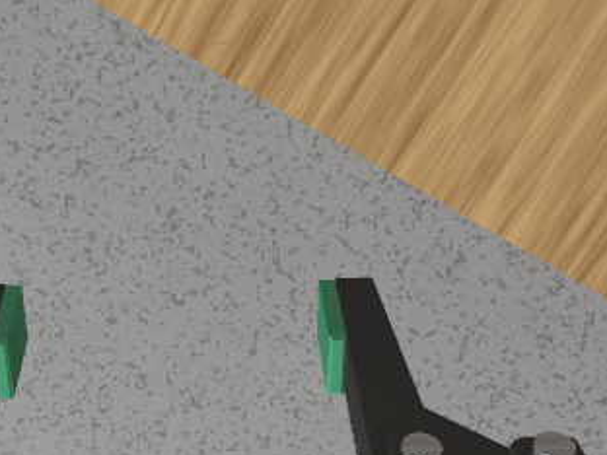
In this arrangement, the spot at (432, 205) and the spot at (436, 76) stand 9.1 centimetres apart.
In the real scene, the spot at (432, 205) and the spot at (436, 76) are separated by 9.1 centimetres, point to point.
